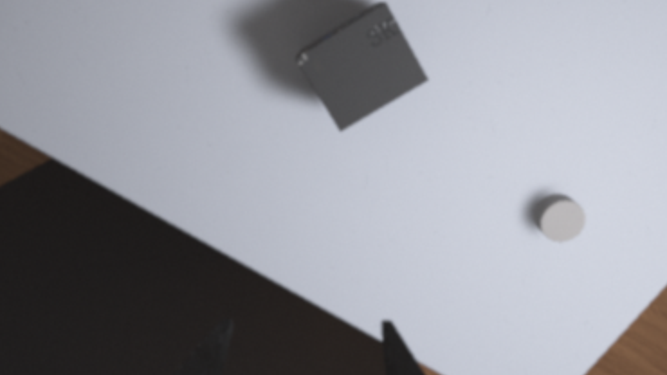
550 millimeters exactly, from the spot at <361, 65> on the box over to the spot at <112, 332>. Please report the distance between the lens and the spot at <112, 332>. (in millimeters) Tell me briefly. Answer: 731 millimeters.
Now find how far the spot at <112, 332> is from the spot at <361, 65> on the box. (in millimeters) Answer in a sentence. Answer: No need to estimate: it's 550 millimeters.
